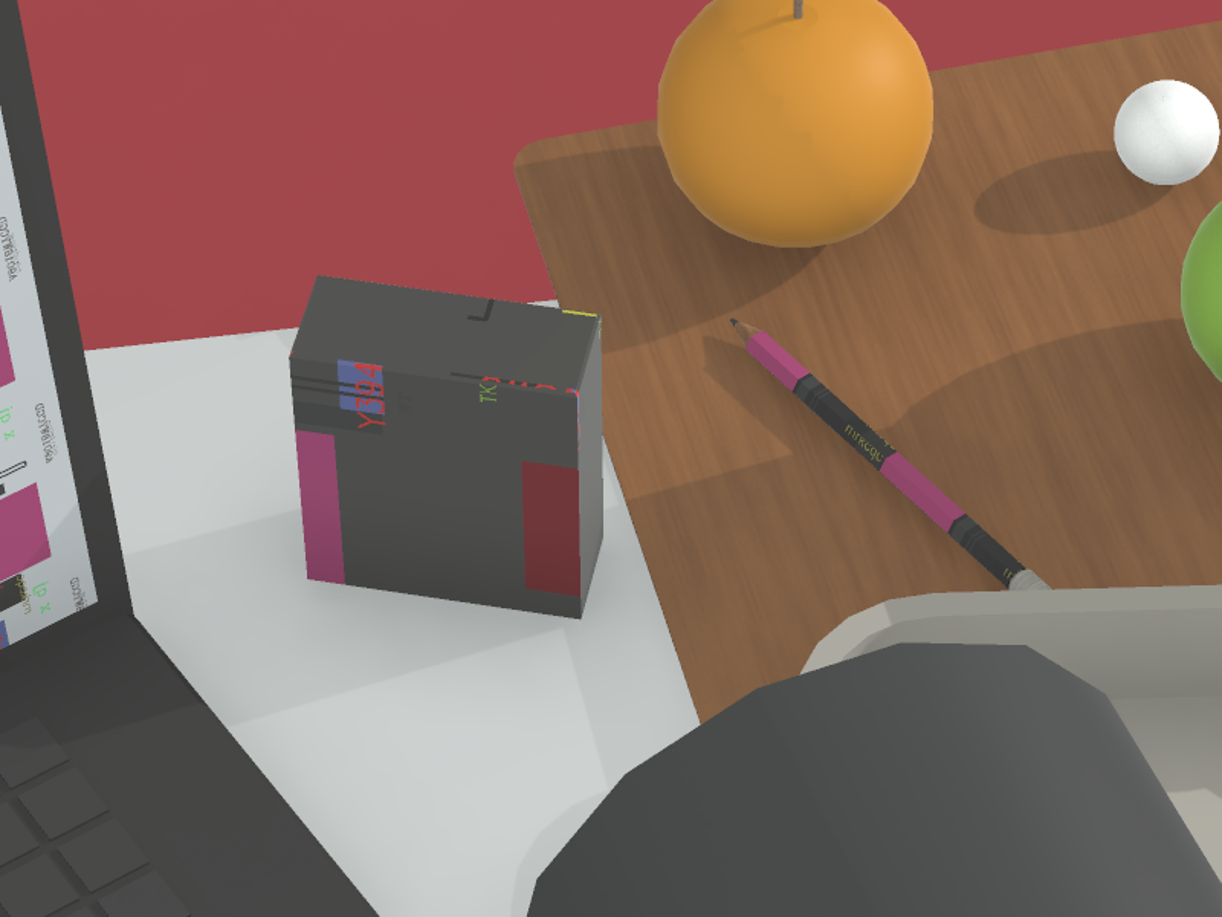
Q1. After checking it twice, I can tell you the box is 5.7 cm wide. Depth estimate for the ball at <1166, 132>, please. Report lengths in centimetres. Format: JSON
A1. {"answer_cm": 90.9}

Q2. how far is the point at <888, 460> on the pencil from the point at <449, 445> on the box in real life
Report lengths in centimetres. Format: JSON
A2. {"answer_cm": 9.3}

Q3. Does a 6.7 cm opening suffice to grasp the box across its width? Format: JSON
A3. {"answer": true}

